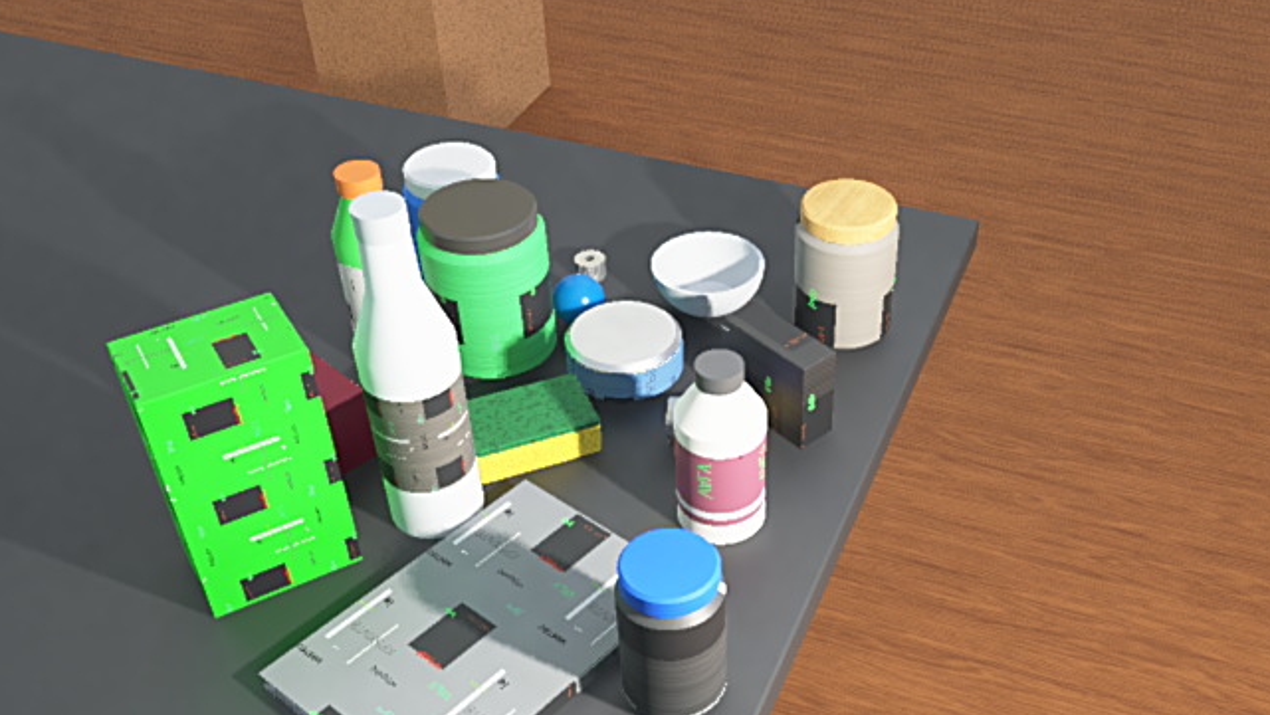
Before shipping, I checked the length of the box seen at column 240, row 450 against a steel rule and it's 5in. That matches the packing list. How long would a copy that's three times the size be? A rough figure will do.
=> It works out to 15in.
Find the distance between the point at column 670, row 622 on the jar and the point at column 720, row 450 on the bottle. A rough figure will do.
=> Straight line: 4in.
